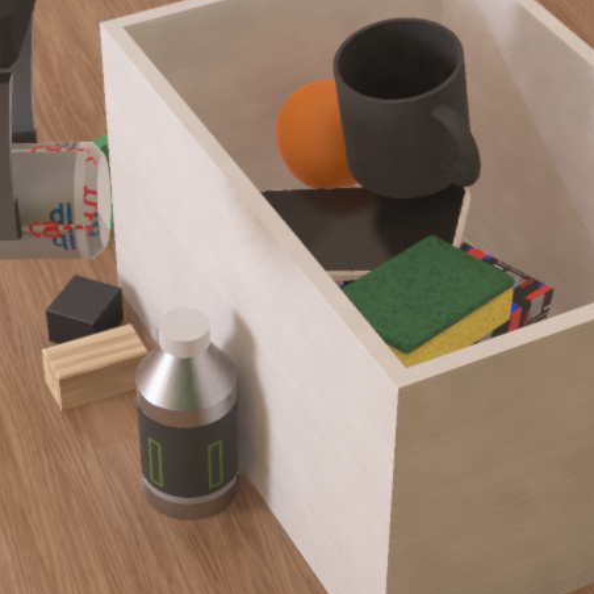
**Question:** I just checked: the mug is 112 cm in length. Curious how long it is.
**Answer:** 112 cm can't be right. It looks like about 112 millimetres.

